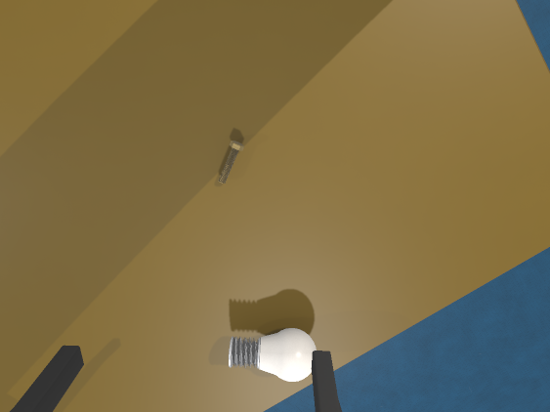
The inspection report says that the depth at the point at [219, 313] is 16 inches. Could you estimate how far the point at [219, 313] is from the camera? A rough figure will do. 16 inches
